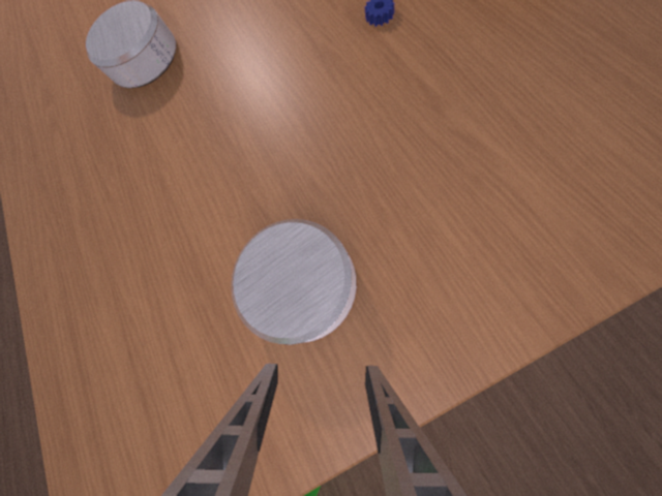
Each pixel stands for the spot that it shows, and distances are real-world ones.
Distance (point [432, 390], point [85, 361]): 28 centimeters
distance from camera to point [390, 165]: 23.5 centimeters
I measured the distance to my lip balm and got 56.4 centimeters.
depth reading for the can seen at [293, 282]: 18.8 centimeters
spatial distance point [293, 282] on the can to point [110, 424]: 19.1 centimeters
